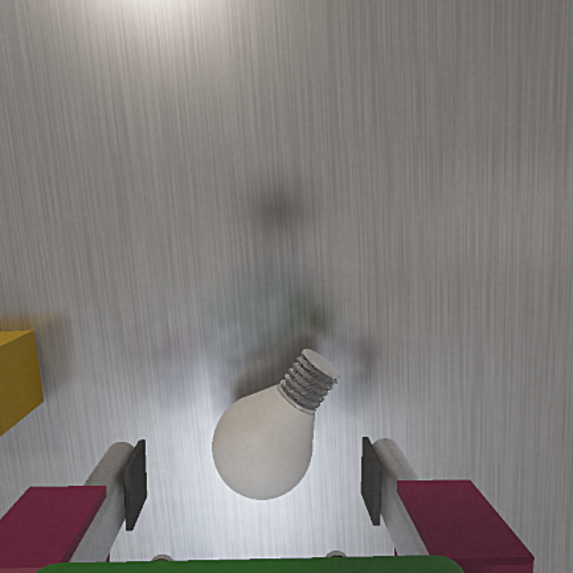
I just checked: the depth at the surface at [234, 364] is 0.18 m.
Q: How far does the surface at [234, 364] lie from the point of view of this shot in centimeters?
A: 18 cm
